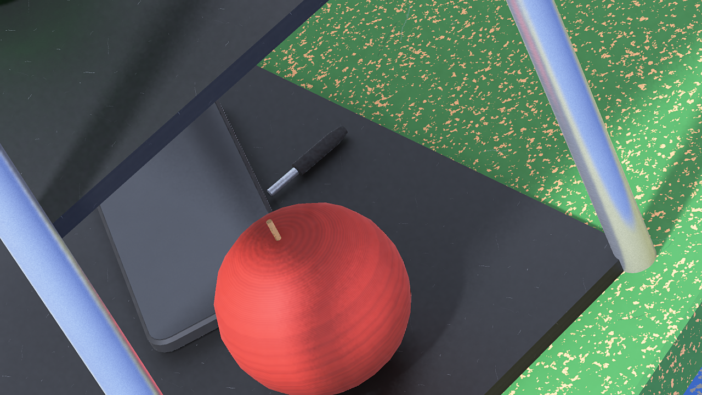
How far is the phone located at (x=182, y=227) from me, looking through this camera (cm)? about 106.9 cm
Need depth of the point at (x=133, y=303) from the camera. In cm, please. about 105.6 cm
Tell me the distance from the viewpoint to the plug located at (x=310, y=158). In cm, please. about 107.4 cm
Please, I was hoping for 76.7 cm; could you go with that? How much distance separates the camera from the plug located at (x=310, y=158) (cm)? about 107.4 cm
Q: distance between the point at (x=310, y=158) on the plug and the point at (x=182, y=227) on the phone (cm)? about 6.8 cm
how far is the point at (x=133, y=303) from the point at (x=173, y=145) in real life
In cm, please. about 9.6 cm
